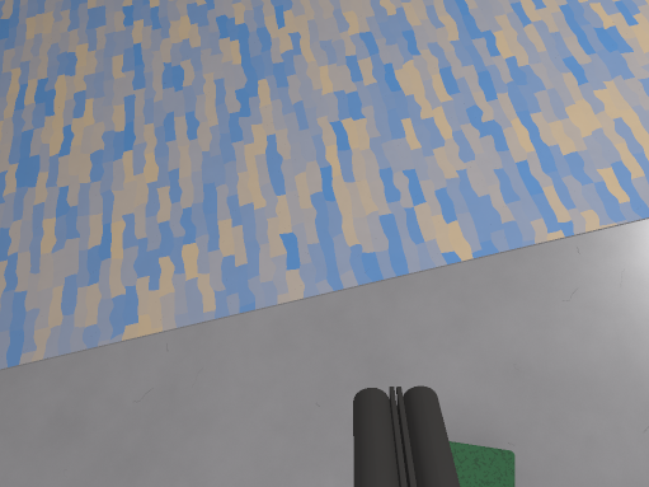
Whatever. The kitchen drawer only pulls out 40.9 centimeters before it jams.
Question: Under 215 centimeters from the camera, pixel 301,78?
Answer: Yes

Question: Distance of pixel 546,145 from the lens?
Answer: Depth: 129.3 centimeters.

